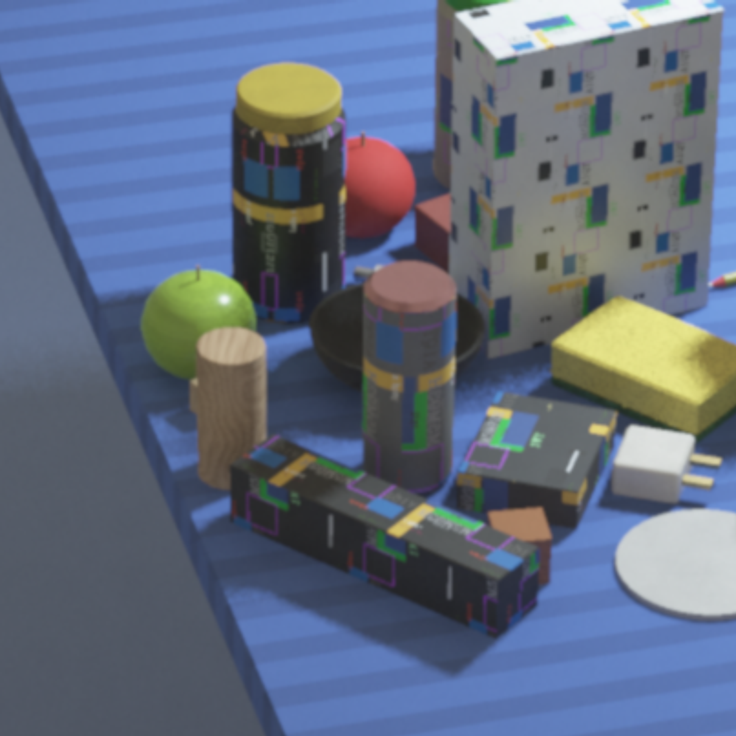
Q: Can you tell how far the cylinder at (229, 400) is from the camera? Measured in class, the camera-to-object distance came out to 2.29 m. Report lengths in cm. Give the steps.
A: Depth = 229.0 cm (your figure)
So the depth is 229.0 cm.
